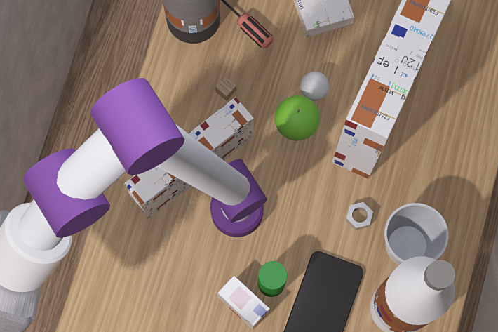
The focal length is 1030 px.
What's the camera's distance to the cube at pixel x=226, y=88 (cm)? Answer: 141 cm
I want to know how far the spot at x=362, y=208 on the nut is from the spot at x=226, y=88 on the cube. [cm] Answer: 25 cm
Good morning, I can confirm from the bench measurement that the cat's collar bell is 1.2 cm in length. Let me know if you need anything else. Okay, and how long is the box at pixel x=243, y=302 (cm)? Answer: 6 cm
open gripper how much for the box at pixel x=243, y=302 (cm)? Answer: 3 cm
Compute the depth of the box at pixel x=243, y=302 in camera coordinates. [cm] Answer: 132 cm
